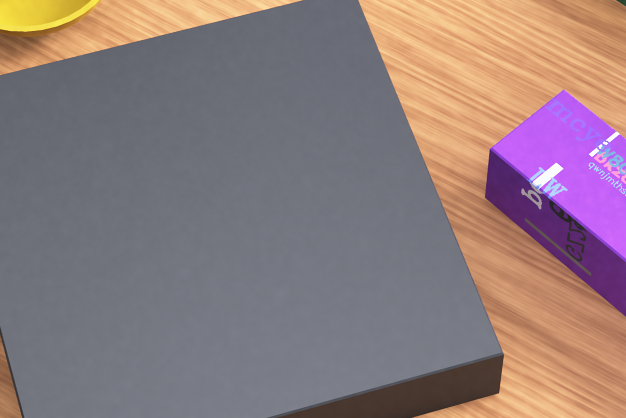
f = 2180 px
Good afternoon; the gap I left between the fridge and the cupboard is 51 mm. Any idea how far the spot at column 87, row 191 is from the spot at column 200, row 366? Approx. 99 mm
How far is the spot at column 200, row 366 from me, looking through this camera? Approx. 869 mm
